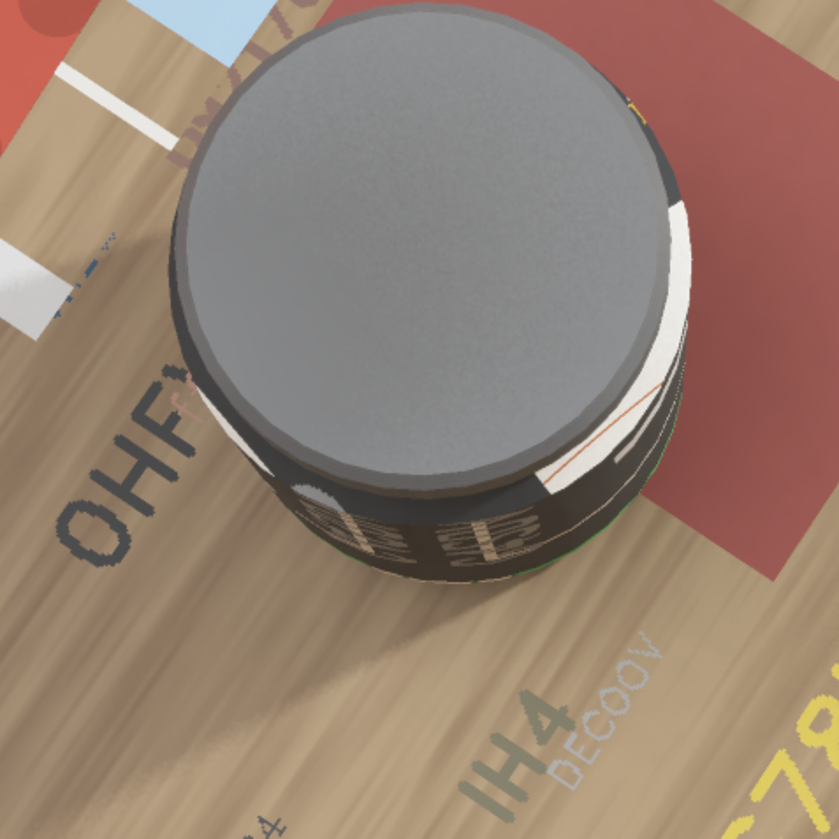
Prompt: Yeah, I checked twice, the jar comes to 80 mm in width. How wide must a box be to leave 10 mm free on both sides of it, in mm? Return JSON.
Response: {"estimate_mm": 100}

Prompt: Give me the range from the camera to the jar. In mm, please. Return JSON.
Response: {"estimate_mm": 553}

